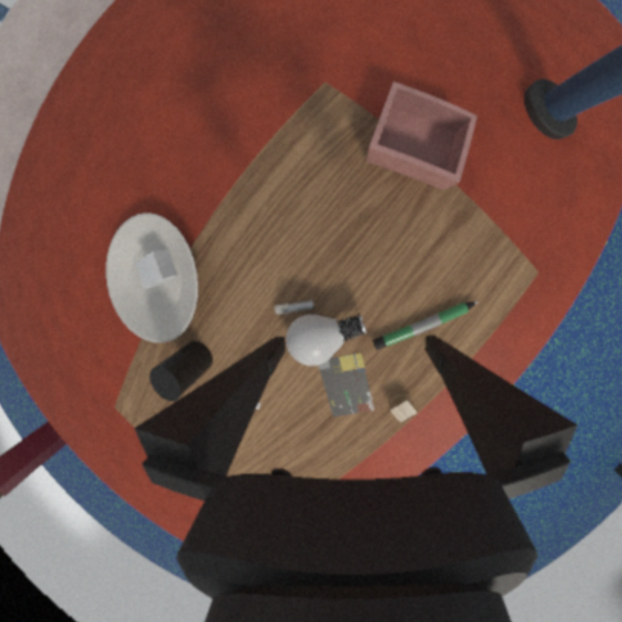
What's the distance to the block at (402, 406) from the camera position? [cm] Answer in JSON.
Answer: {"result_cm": 31.6}
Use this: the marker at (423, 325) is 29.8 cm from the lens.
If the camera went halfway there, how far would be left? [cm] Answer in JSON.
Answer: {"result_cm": 14.9}
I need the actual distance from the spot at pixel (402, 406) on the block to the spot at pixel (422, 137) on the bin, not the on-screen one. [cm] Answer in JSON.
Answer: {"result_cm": 31.8}
